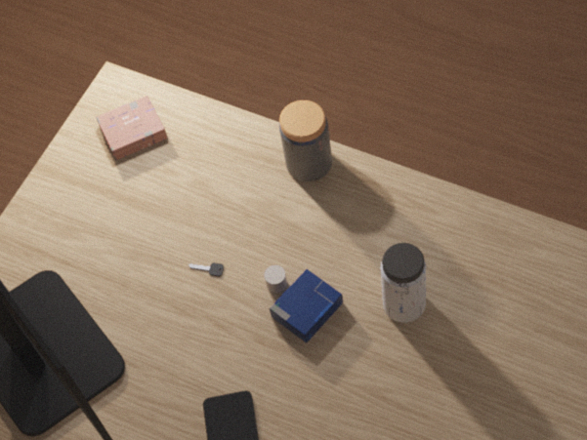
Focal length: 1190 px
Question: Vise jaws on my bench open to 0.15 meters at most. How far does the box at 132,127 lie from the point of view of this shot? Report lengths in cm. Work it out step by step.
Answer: Real size ~ 8.8 cm
Opposite edges: (105, 138), (157, 116)
Apparent size = sqrt((157 - 105)**2 + (138 - 116)**2) = 56 px
Depth = focal length * real size / apparent size = 1190 * 8.8 / 56 = 187.0 cm
